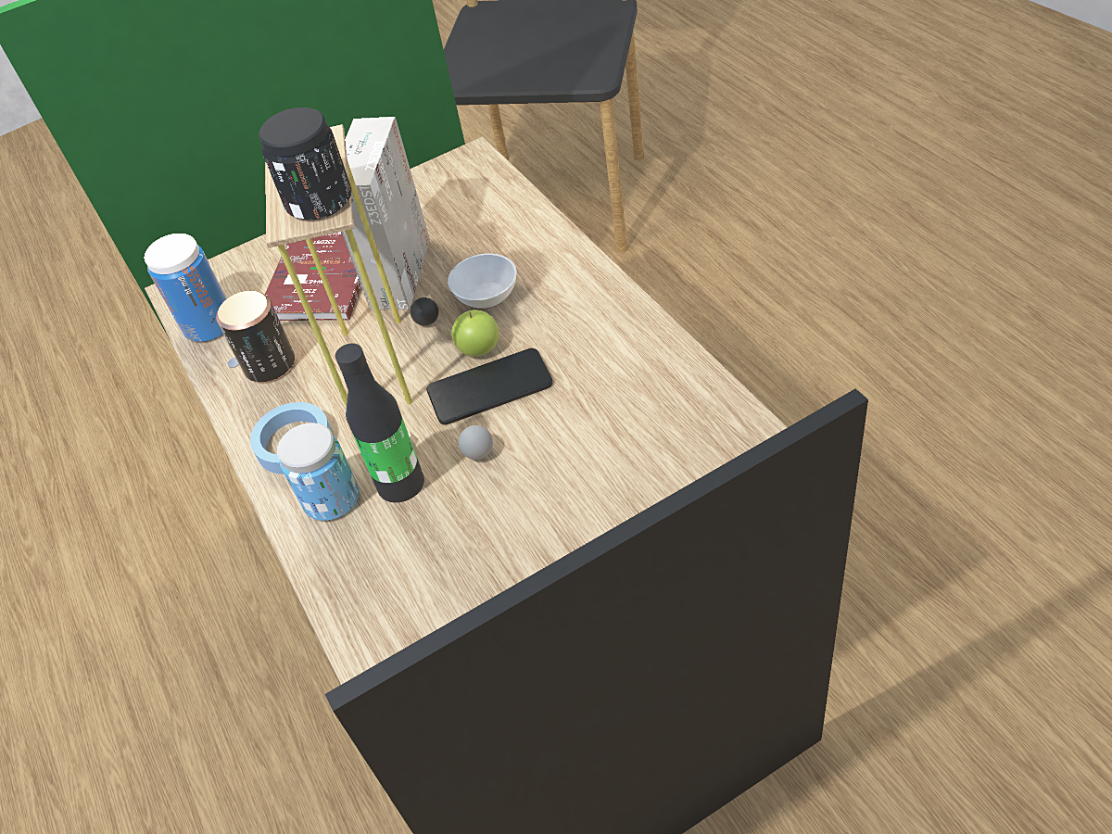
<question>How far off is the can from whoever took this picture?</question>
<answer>It's 138 cm away.</answer>
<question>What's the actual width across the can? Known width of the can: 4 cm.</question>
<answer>It's 4 cm.</answer>
